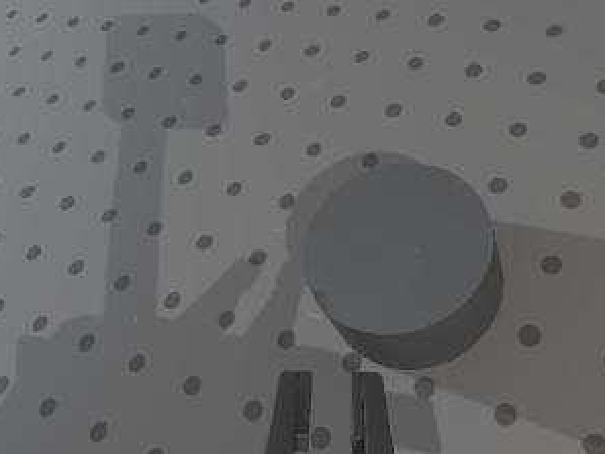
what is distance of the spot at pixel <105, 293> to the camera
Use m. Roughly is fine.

0.28 m.

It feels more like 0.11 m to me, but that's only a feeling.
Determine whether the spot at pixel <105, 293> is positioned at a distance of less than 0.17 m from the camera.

No.

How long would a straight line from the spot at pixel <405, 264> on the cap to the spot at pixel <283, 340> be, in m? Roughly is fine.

0.06 m.

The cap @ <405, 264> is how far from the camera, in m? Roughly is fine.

0.21 m.

